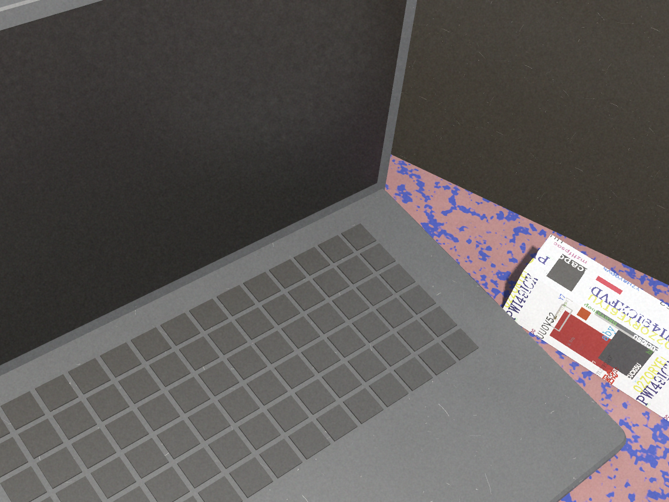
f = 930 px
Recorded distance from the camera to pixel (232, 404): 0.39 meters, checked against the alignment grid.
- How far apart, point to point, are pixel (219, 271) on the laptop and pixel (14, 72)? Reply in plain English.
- The 3D distance between pixel (219, 271) on the laptop and pixel (14, 72) comes to 0.159 meters.
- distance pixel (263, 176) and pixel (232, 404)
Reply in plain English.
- The segment joining pixel (263, 176) and pixel (232, 404) has a length of 0.101 meters.
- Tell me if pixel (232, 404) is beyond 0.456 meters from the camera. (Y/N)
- N.
